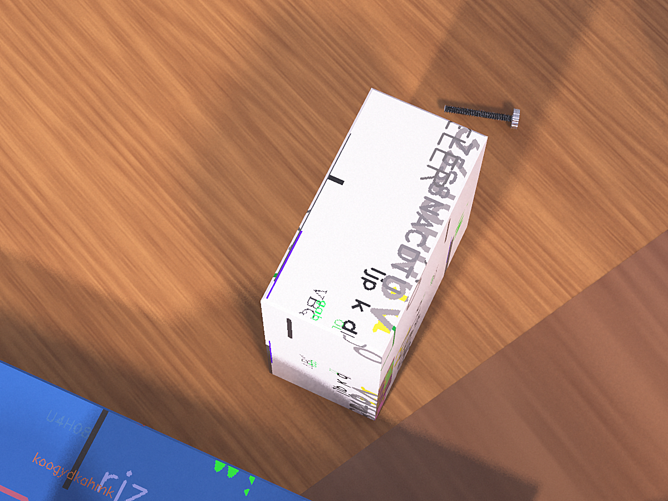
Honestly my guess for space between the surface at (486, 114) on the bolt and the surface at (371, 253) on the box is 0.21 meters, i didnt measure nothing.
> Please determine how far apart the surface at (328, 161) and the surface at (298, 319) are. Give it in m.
about 0.106 m
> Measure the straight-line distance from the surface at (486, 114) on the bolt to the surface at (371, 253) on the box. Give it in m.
about 0.11 m
